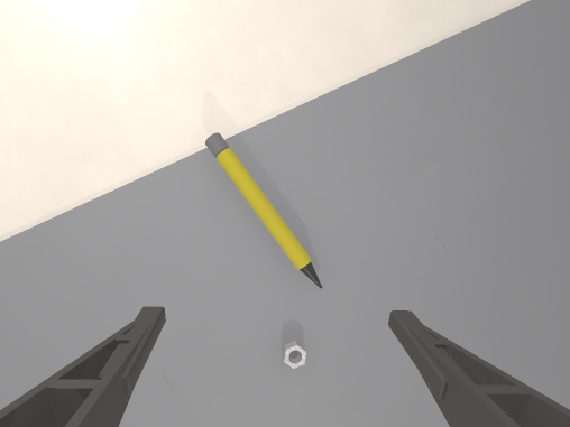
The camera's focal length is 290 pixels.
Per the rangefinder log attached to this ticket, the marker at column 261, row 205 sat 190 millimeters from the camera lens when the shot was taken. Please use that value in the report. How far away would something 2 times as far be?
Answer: 380 millimeters.
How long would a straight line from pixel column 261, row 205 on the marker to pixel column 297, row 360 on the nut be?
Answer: Approx. 110 millimeters.
